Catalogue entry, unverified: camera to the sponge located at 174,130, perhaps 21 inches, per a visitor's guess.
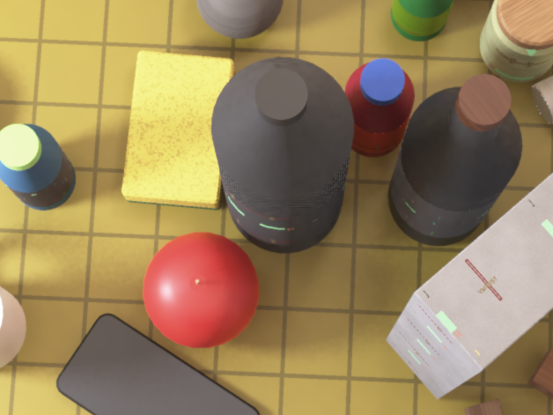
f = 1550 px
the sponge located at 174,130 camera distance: 46 inches.
